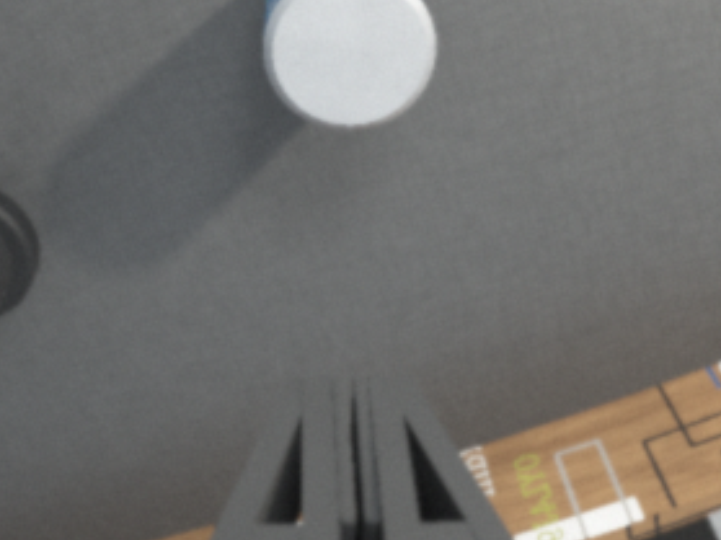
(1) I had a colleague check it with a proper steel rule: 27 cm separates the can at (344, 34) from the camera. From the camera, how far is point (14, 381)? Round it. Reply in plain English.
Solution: 43 cm from the camera.
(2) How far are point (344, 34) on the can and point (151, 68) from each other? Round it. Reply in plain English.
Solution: It comes to 12 cm.
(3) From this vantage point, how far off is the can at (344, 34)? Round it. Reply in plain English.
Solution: It's 27 cm away.
